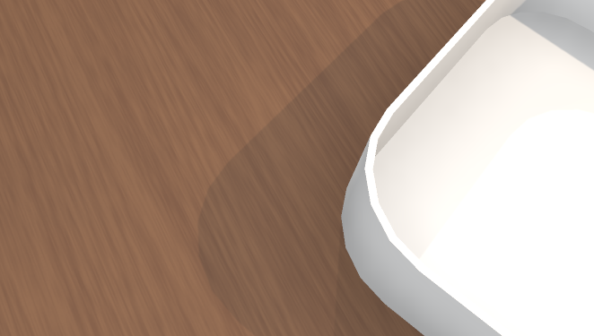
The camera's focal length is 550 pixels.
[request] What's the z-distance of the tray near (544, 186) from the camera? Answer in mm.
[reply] 254
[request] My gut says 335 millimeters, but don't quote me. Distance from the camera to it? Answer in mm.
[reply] 254
